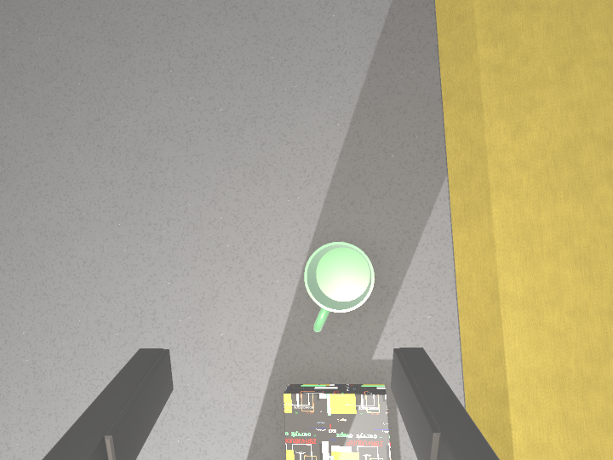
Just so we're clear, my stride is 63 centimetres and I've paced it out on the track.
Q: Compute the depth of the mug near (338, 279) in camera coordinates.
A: Maybe 46.4 centimetres.
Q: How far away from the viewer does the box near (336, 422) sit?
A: 41.6 centimetres.
